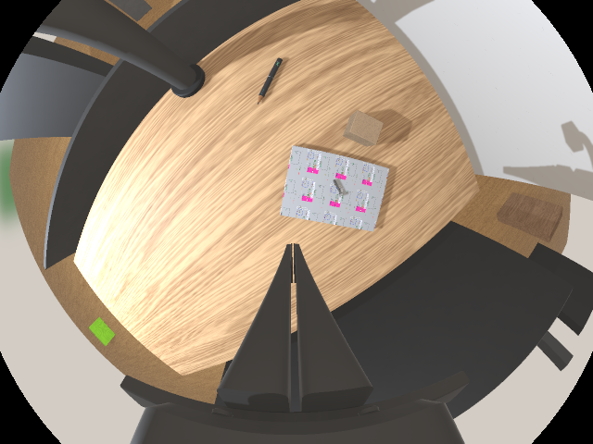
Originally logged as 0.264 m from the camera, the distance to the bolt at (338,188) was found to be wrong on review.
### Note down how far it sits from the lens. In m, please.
0.42 m

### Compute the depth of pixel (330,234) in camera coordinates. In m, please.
0.473 m

